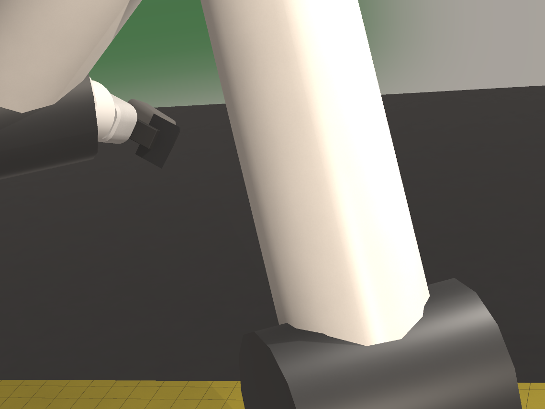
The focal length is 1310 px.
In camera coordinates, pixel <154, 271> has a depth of 394.2 centimetres.
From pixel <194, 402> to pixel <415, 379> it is 52.2 centimetres.
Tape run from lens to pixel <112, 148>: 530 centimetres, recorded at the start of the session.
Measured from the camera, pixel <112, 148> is 530 centimetres away.
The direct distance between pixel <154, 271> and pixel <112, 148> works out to 147.6 centimetres.
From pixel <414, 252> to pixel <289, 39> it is 12.5 centimetres.
